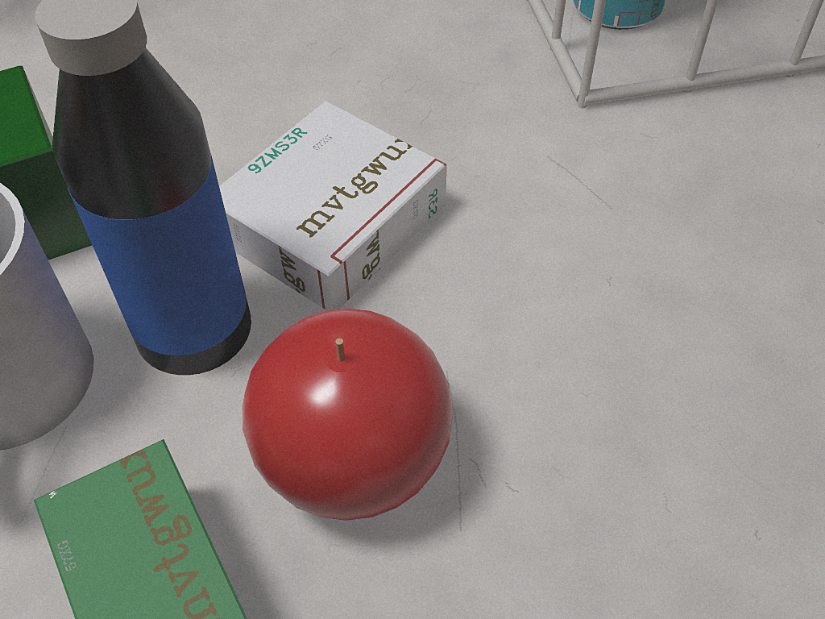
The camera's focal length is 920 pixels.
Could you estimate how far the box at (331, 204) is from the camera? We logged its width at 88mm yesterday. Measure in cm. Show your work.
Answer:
Real size ≈ 8.8 cm, as given
Edge pixels: (259, 267), (393, 136)
Apparent size = √((393 − 259)² + (267 − 136)²) = 187 px
Depth = focal length × real size / apparent size = 920 × 8.8 / 187 = 43.3 cm
